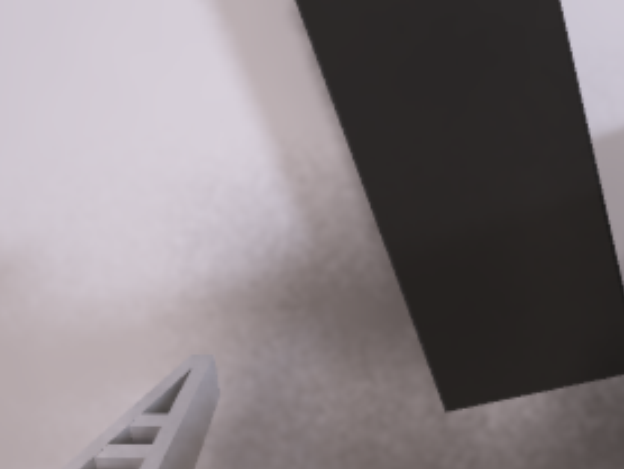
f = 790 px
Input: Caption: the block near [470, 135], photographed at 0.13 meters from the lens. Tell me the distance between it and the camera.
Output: Measured from the camera, the block near [470, 135] is 0.13 meters away.
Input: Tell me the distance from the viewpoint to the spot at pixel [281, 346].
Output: The range from the camera to the spot at pixel [281, 346] is 0.186 meters.
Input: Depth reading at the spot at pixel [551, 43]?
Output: The camera depth at the spot at pixel [551, 43] is 0.12 meters.
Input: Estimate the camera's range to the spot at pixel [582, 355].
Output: The spot at pixel [582, 355] sits 0.149 meters from the camera.
